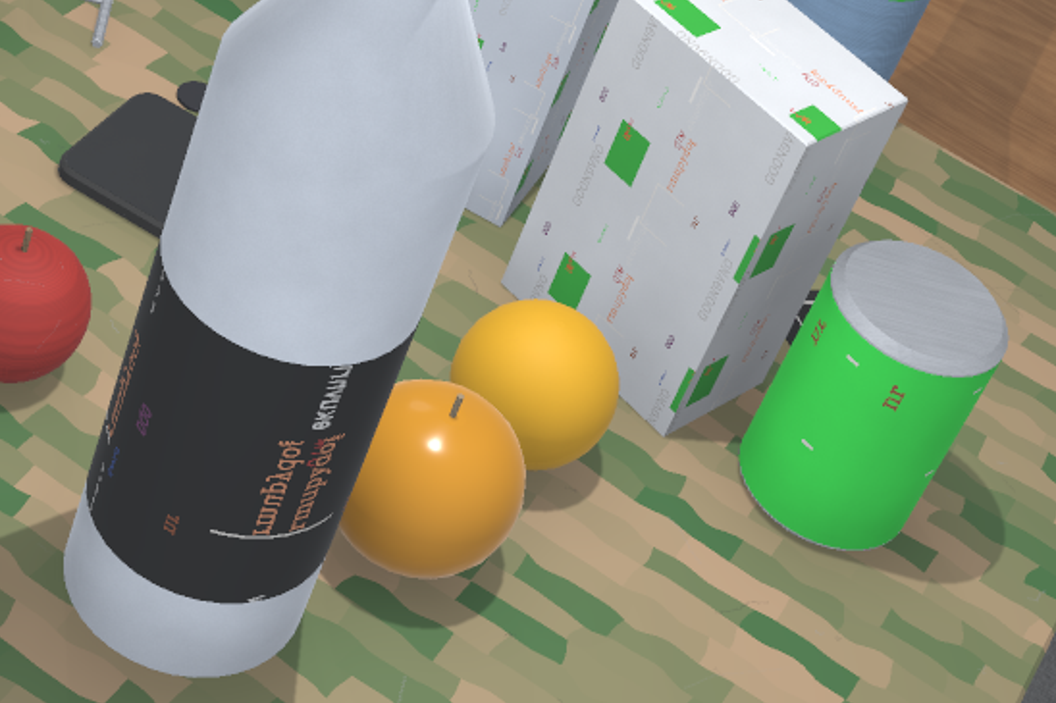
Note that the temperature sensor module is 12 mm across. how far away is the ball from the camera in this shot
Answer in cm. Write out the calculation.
True size ~ 6.4 cm
Edges: (487, 314), (598, 438)
Size in pixels = sqrt((598 - 487)**2 + (438 - 314)**2) = 166 px
Focal length ~ 2550 px
Distance from the camera = focal length * true size / size in pixels = 2550 * 6.4 / 166 = 98.3 cm
